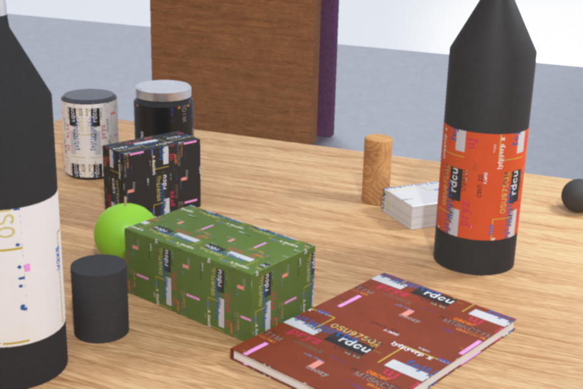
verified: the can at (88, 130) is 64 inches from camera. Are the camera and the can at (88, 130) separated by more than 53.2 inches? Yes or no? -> Yes
